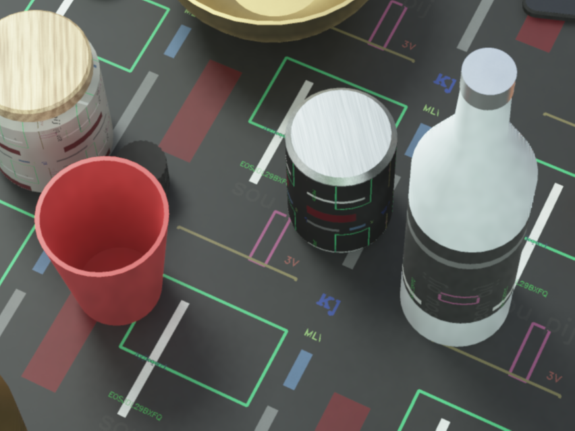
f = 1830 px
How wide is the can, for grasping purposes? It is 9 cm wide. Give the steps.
Real size = 9.0 cm, as given
There's nothing to calculate: the width is 9.0 cm.
